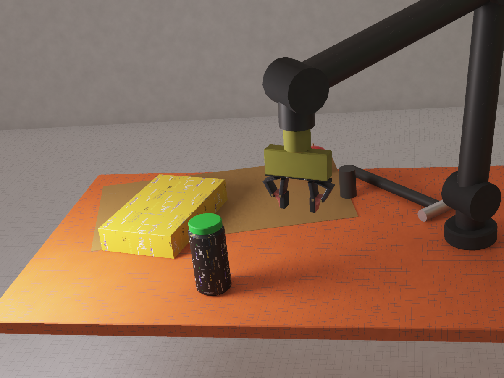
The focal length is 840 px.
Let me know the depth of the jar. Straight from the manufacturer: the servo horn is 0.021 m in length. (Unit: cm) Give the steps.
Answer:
Actual size ≈ 15.8 cm
Endpoints: (203, 214), (215, 295)
Size in the image = sqrt((215 - 203)^2 + (295 - 214)^2) = 82 px
Depth = focal length * actual size / size in the image = 840 * 15.8 / 82 = 161.9 cm
